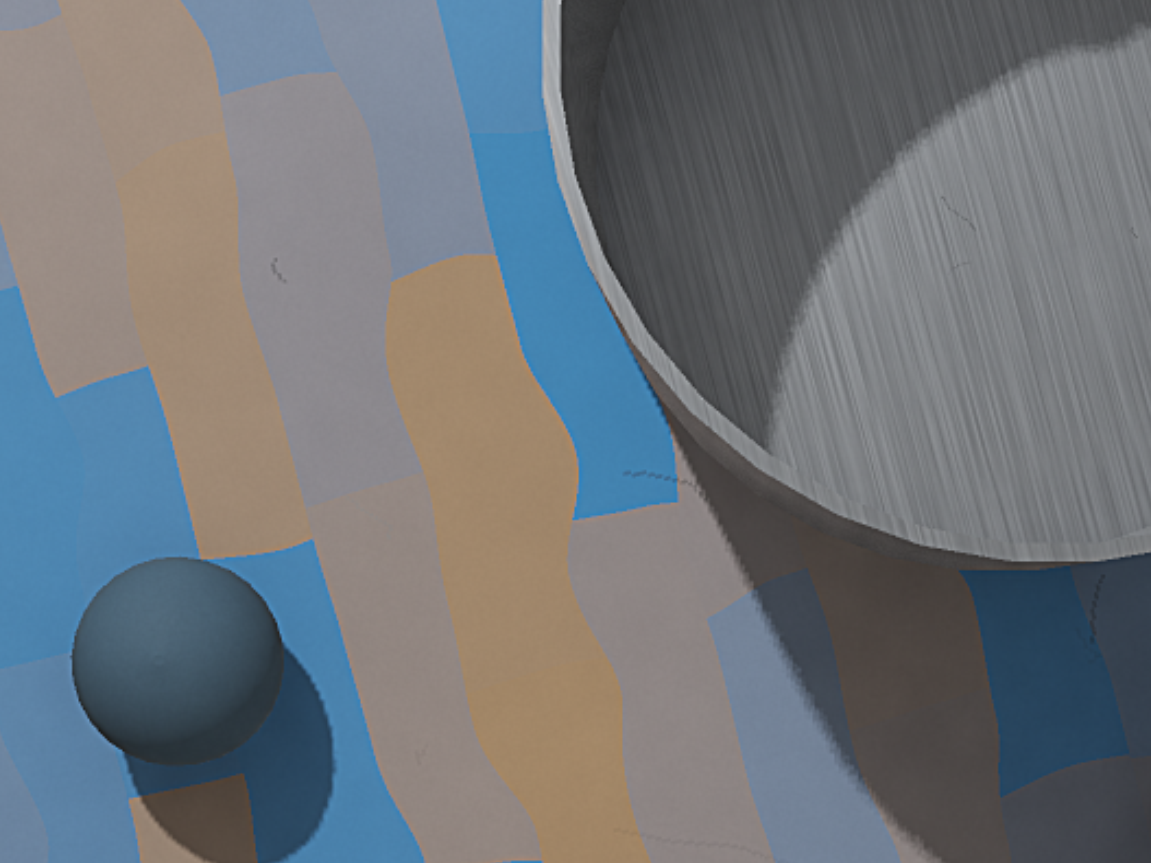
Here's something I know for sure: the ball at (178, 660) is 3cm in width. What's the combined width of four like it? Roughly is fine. 12cm
